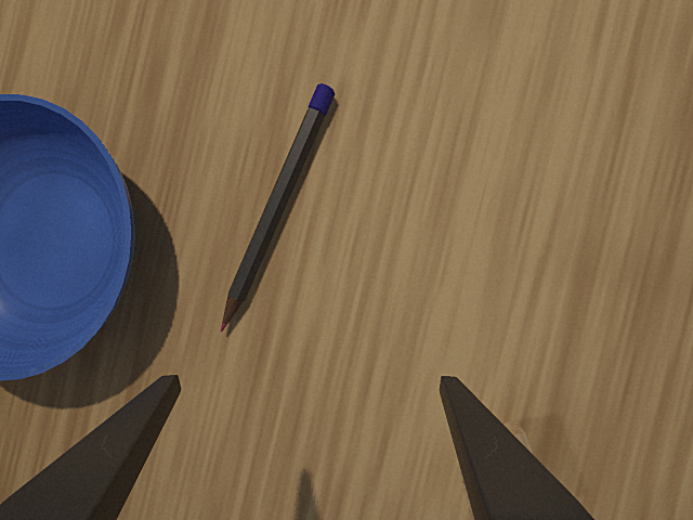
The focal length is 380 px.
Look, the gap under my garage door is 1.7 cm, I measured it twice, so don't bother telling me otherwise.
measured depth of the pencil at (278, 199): 18.1 cm
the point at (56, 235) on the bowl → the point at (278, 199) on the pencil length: 12.4 cm
